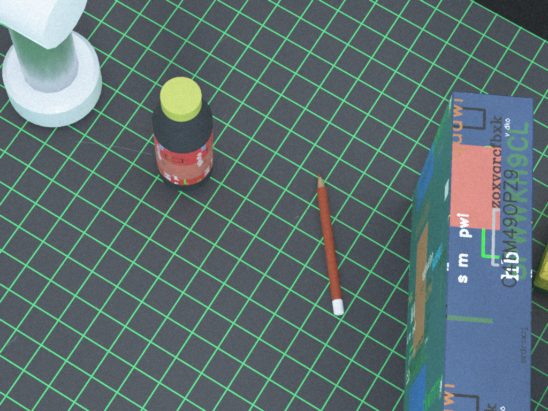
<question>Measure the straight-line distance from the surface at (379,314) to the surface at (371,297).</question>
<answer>Around 15 mm.</answer>
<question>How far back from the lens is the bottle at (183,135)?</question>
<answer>The camera is 1004 mm from the bottle at (183,135).</answer>
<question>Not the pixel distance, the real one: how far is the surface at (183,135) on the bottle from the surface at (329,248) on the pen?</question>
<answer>Around 162 mm, point to point.</answer>
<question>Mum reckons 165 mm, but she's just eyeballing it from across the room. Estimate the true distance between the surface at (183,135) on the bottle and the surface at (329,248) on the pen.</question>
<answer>Estimated: 162 mm.</answer>
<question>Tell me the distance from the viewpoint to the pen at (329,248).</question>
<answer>Its depth is about 1084 mm.</answer>
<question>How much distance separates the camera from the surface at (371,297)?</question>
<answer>Around 1080 mm.</answer>
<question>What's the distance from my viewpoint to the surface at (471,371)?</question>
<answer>Around 851 mm.</answer>
